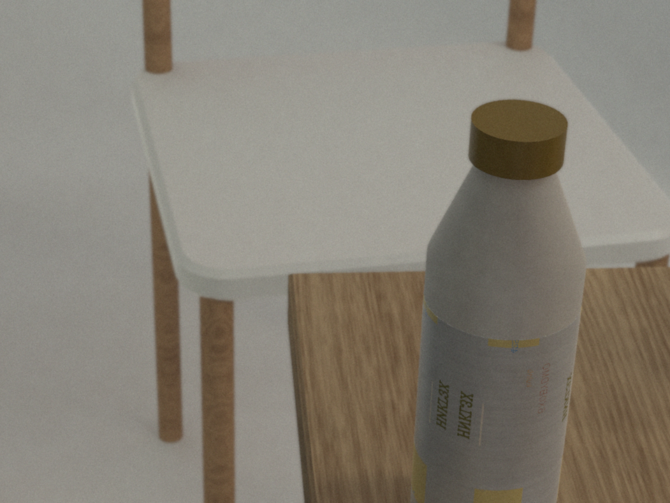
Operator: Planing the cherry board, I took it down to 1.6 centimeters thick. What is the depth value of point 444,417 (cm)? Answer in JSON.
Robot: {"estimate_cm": 51.7}
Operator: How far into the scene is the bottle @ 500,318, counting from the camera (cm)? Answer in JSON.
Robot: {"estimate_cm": 48.9}
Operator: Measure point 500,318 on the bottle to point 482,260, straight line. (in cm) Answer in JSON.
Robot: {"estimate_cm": 2}
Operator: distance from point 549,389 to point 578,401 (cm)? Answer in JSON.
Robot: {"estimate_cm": 12.2}
